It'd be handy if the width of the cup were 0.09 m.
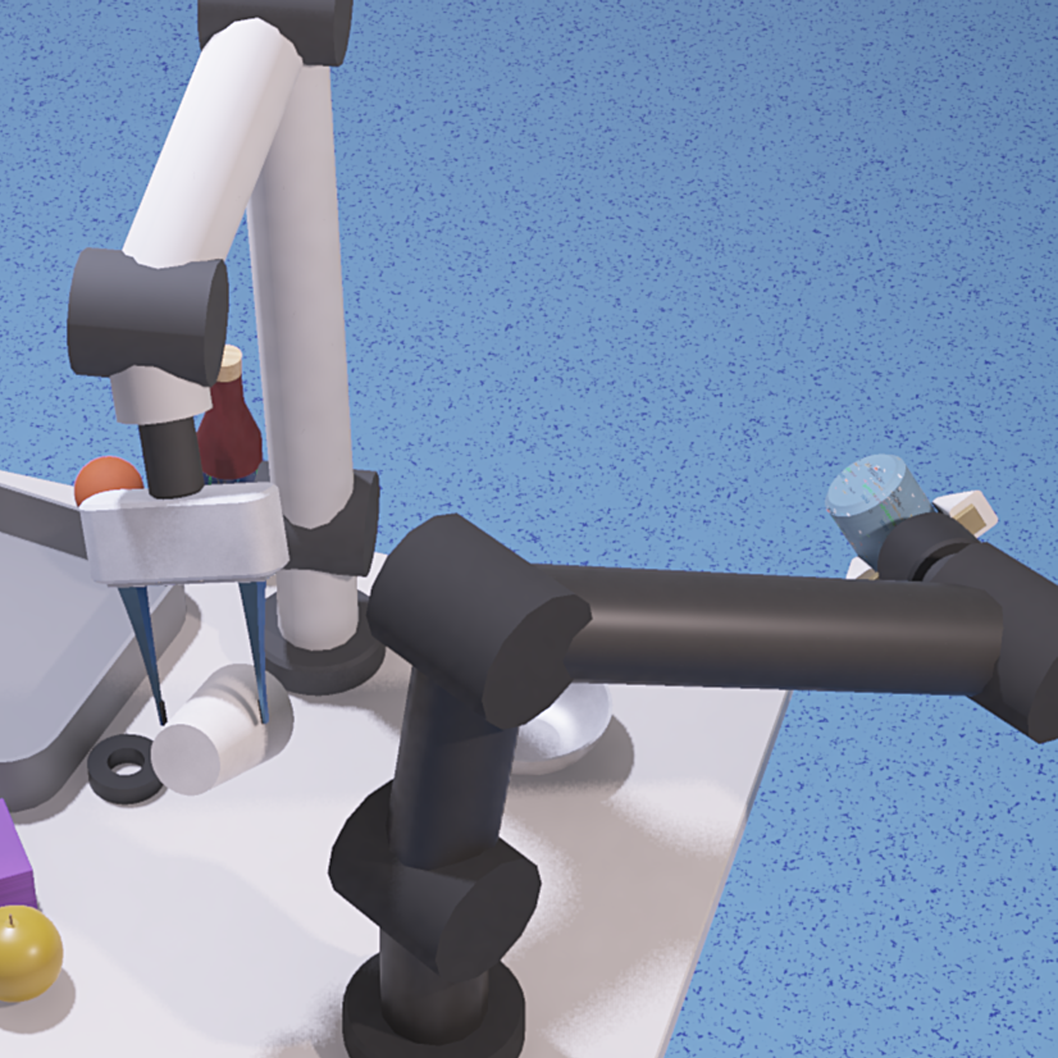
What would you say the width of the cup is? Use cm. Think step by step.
Distance from the camera: about 240.0 cm
Opposite edges: (189, 700), (255, 766)
Apparent size = sqrt((255 - 189)^2 + (766 - 700)^2) = 93 px
Focal length: about 3310 px
True size = distance from the camera * apparent size / focal length = 240.0 * 93 / 3310 = 6.7 cm
